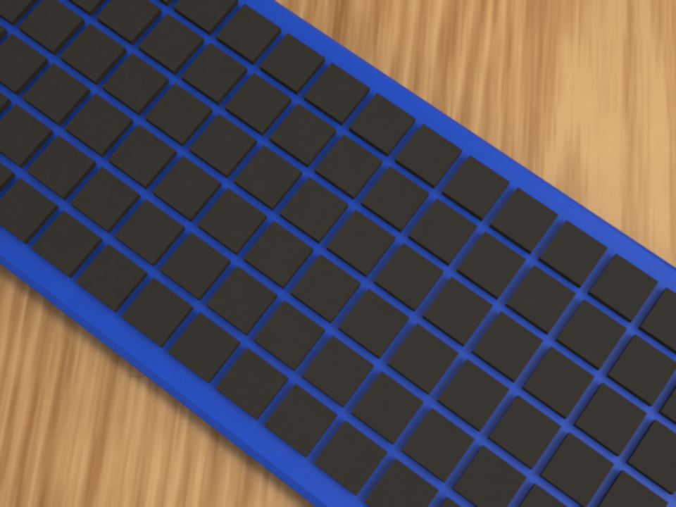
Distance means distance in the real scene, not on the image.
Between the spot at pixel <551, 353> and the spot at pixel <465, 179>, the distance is 6 centimeters.
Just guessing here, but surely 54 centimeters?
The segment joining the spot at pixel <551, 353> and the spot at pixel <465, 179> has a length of 6 centimeters.
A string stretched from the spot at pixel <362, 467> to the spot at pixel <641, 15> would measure 19 centimeters.
